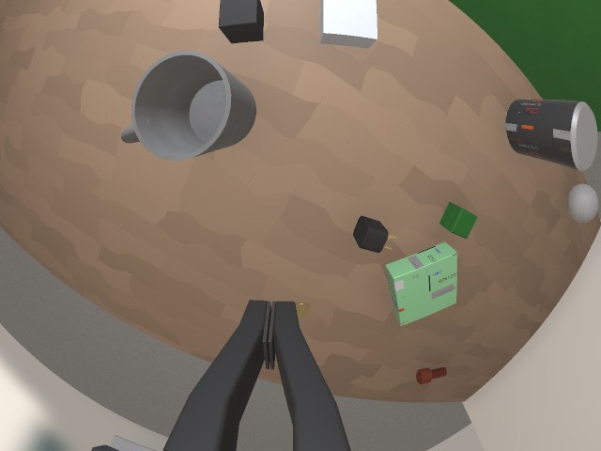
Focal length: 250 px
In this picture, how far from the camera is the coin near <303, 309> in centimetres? 30.5
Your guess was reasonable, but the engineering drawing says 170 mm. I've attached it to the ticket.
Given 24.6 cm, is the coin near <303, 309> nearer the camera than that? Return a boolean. true
